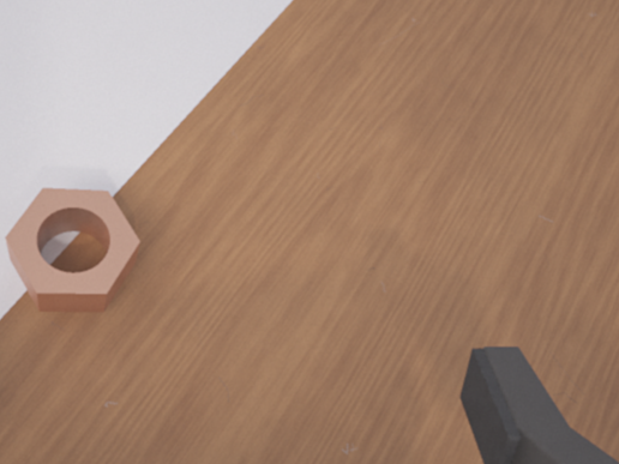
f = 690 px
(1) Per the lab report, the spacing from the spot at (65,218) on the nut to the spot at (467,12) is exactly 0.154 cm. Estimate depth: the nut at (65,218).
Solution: about 0.158 m
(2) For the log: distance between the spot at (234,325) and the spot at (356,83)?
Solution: about 0.087 m
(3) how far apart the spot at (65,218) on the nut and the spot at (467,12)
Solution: 0.154 cm can't be right. It looks like about 0.154 m.
